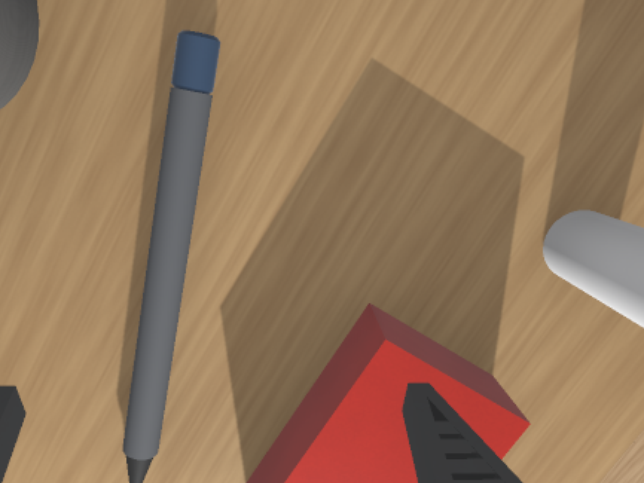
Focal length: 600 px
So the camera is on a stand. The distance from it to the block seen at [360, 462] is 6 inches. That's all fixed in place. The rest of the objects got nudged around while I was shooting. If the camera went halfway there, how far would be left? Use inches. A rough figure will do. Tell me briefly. That would be 3 inches.
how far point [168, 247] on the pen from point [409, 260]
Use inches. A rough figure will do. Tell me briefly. 3 inches
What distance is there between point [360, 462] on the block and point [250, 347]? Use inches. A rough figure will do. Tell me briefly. It comes to 2 inches.
